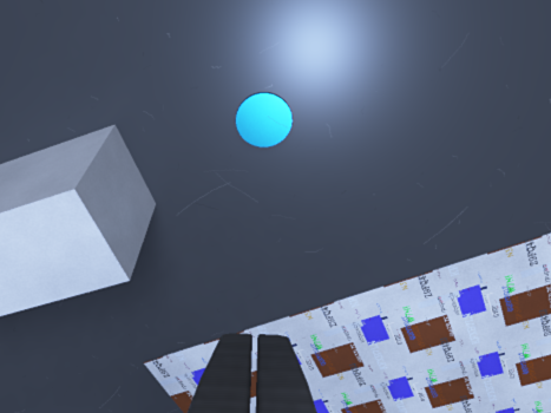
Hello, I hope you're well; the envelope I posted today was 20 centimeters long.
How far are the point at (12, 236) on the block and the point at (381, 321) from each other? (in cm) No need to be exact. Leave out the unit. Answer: 19
